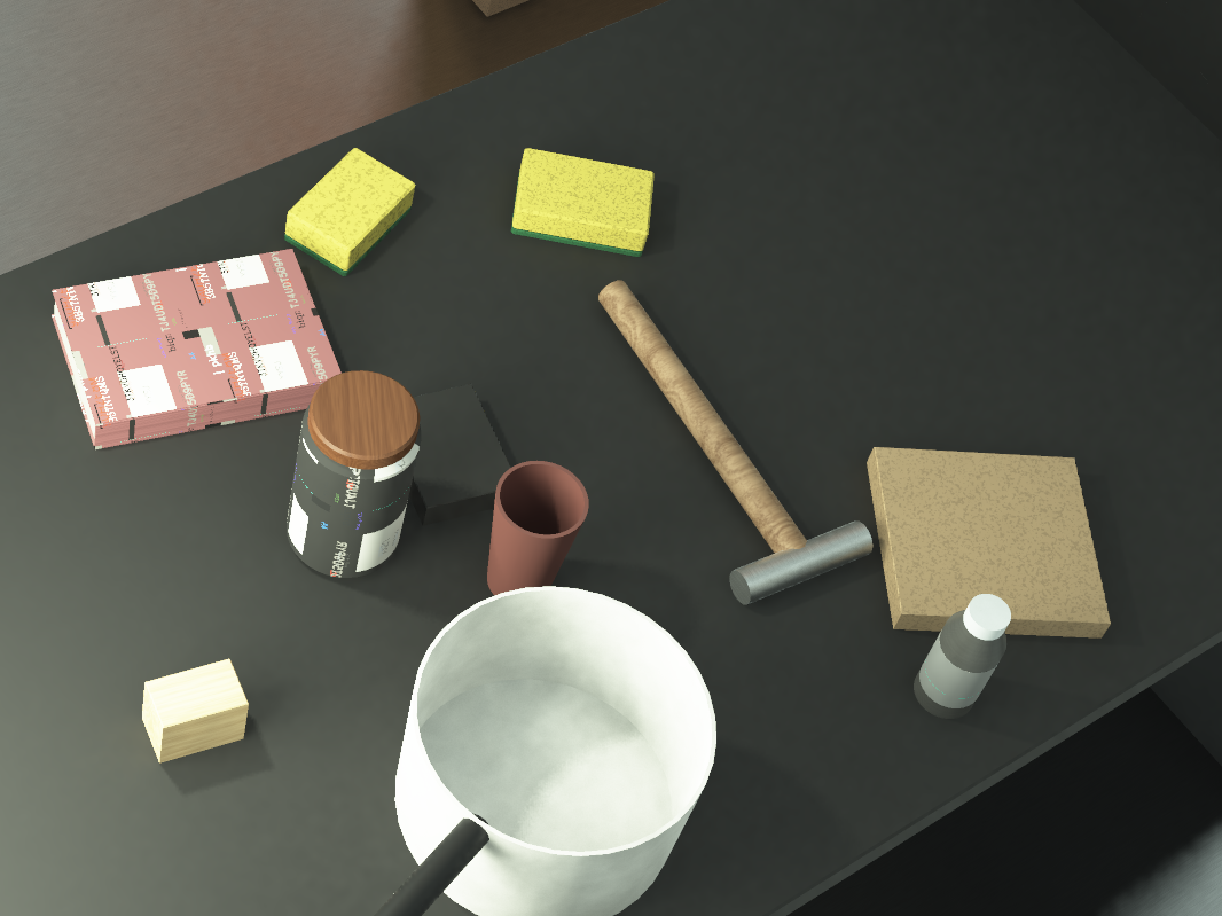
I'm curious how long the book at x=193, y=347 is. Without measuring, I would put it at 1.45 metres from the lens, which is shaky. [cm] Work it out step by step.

Depth ~ 188.8 cm
Endpoints: (70, 370), (320, 322)
Apparent span = sqrt((320 - 70)**2 + (370 - 322)**2) = 255 px
Focal length ~ 2550 px
Physical span = depth * apparent span / focal length = 188.8 * 255 / 2550 = 18.9 cm
